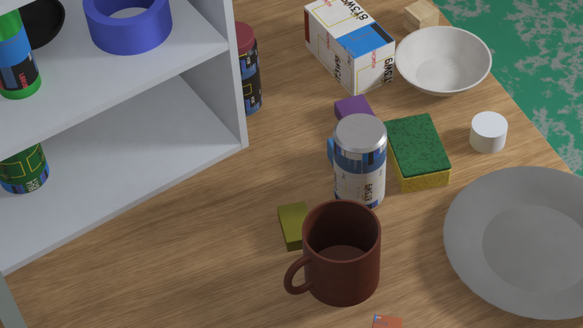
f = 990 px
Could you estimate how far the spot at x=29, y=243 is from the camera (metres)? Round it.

Roughly 1.3m.

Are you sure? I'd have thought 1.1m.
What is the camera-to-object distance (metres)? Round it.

Roughly 1.3m.

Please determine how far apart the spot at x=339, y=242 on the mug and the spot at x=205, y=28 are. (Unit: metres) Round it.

Roughly 0.3m.

